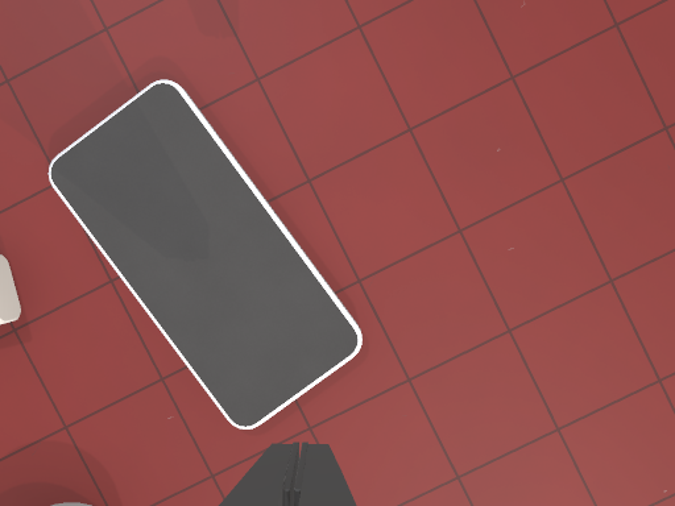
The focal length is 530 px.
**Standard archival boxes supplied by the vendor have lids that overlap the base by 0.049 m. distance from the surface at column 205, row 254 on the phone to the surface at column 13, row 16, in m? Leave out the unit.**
0.138

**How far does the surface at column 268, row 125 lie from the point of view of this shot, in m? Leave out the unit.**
0.238

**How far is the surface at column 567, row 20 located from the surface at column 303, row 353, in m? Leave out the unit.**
0.188

